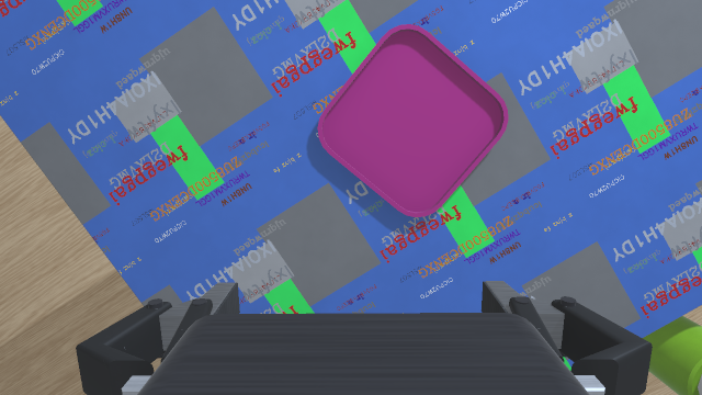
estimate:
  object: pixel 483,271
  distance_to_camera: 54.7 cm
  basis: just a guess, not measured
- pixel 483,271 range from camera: 47.9 cm
